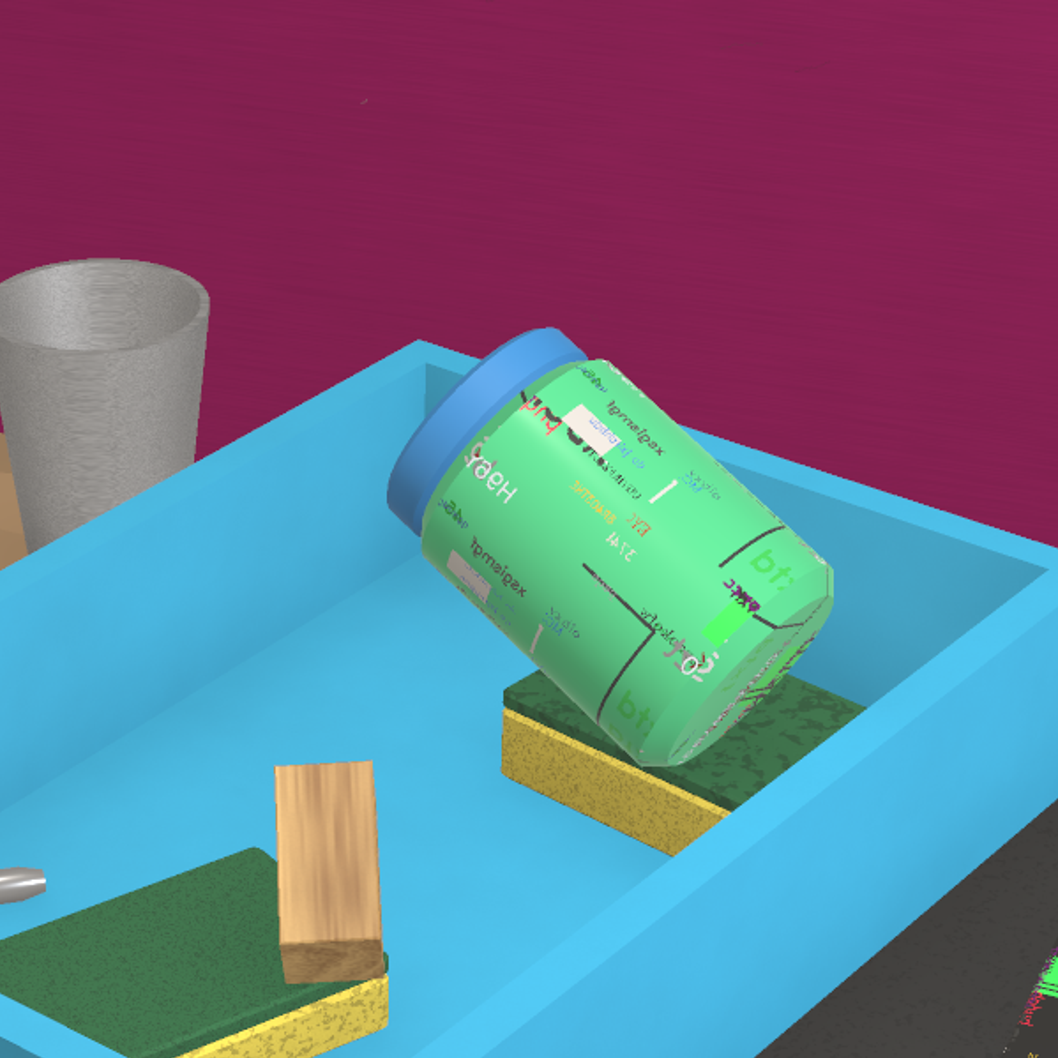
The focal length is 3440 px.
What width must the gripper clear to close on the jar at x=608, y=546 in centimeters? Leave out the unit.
7.7
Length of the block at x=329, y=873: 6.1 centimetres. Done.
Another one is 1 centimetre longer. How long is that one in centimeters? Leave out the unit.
7.1
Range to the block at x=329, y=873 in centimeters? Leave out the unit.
94.2
